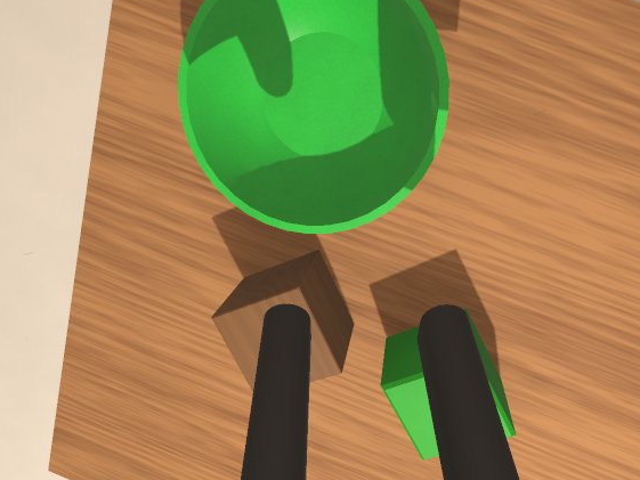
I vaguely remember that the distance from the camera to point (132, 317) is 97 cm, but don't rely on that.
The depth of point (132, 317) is 23.2 cm.
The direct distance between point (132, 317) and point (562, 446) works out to 20.9 cm.
